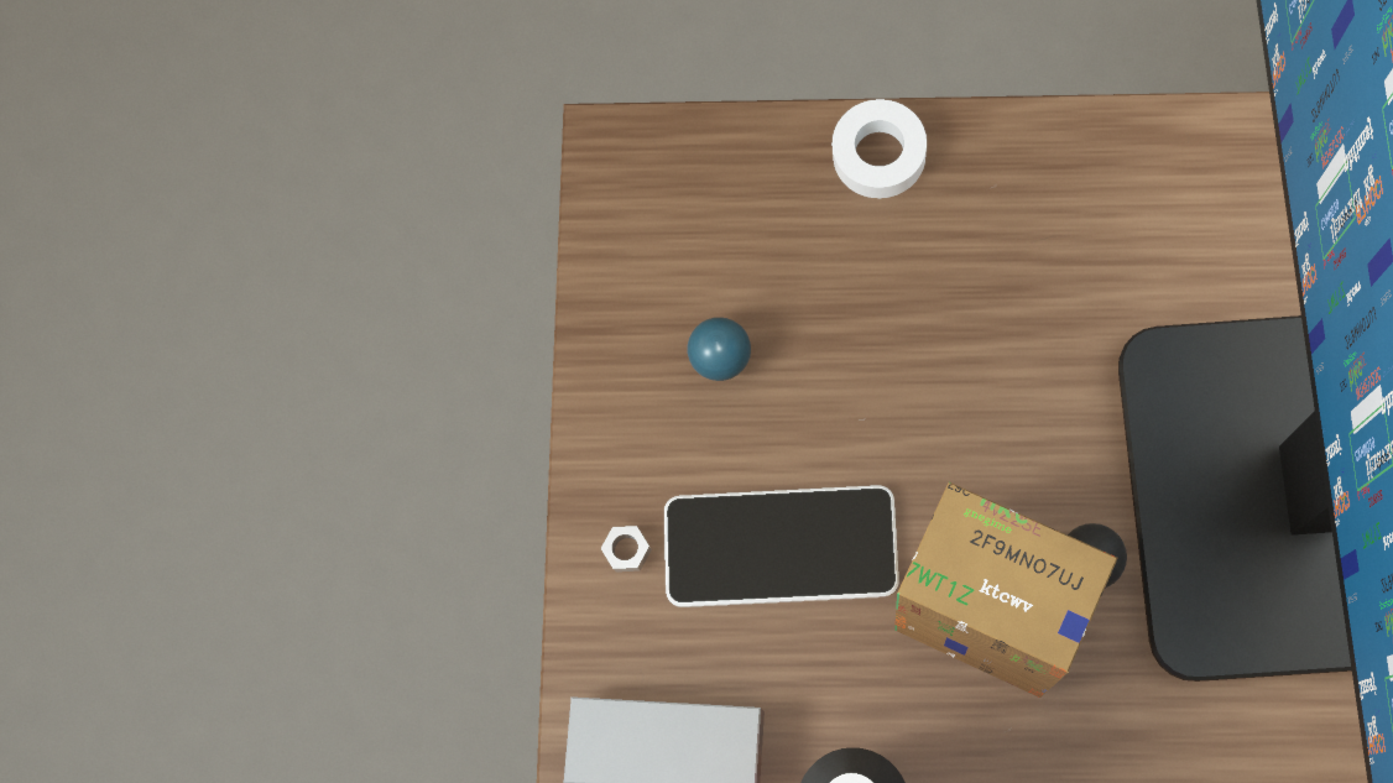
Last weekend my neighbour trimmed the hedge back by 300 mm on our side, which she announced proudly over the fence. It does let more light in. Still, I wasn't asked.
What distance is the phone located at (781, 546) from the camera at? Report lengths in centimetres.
104.4 centimetres.
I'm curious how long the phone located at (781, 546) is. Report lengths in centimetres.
14.1 centimetres.
